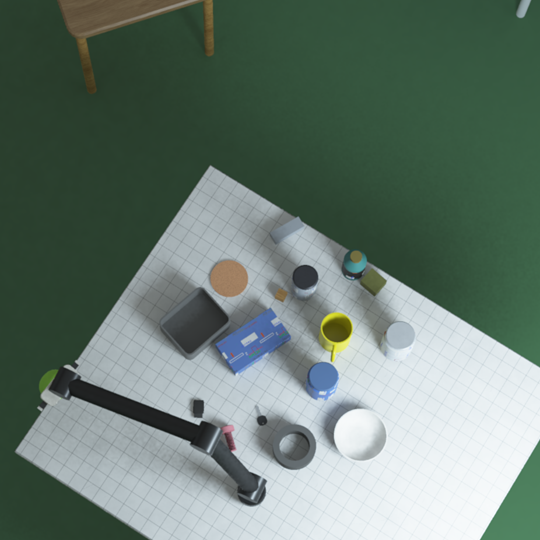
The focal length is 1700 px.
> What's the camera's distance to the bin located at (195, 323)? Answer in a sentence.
The camera is 14.4 feet from the bin located at (195, 323).
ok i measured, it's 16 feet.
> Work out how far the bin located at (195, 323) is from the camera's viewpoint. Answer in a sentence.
The answer is 16 feet.
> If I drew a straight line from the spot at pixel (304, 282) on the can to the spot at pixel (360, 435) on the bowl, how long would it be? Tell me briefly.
Straight line: 1.5 feet.
